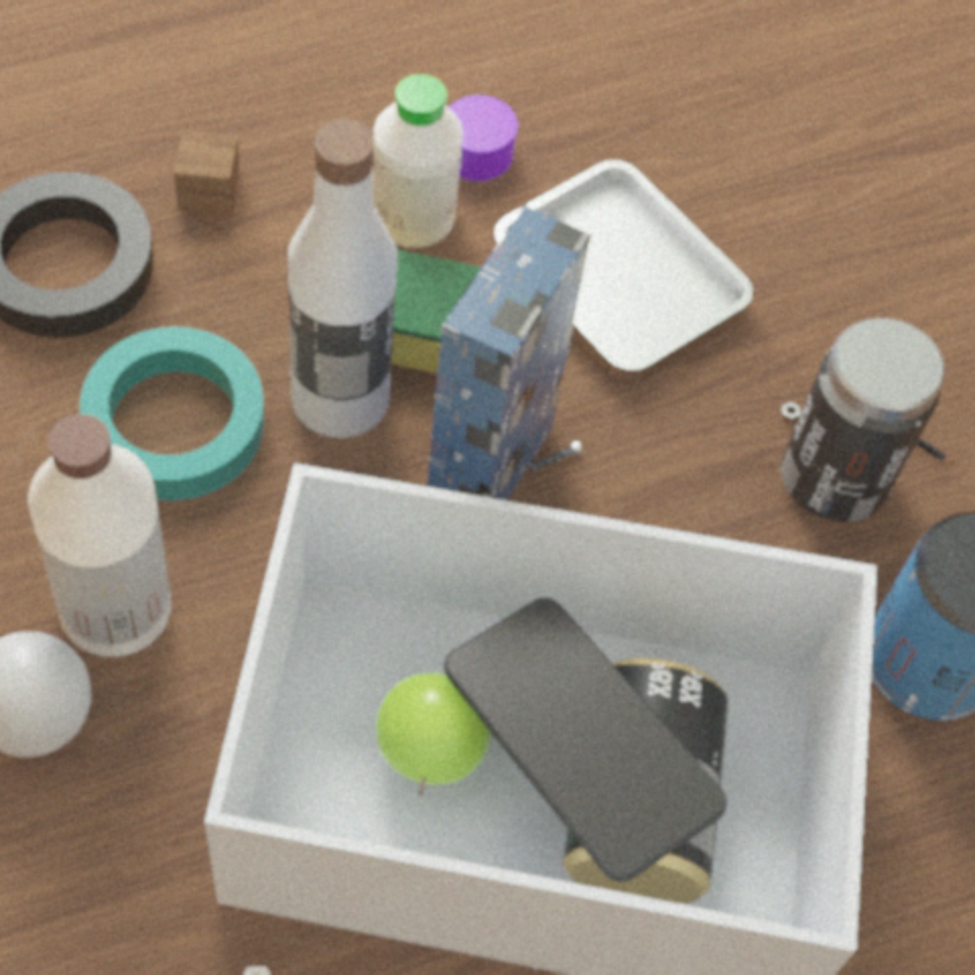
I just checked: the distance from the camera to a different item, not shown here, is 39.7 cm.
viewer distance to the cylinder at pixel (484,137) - 117.1 cm
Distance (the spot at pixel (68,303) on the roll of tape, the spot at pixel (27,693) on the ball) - 28.4 cm
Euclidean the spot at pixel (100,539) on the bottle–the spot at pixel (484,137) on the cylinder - 43 cm
